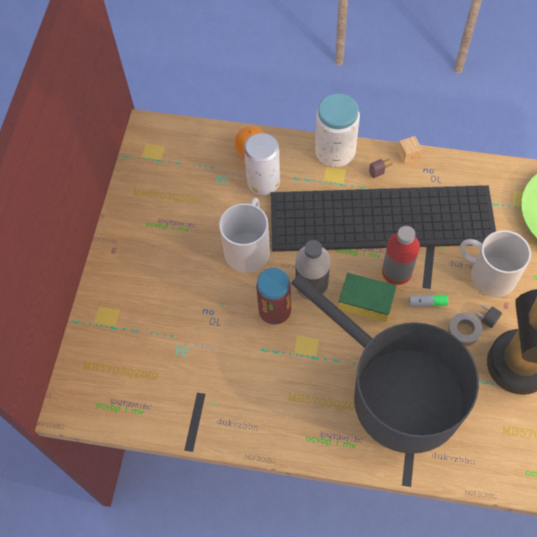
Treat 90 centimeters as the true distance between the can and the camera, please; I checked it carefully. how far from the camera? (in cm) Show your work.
Distance from the camera = 90.0 cm, as given
So the depth is 90.0 cm.
